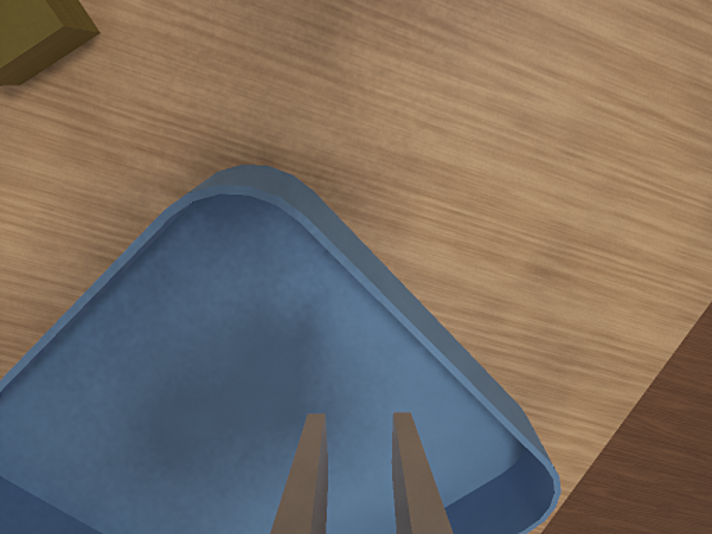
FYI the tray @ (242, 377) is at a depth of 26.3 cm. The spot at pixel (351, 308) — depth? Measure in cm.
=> 24.5
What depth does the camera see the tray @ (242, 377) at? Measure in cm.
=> 26.3
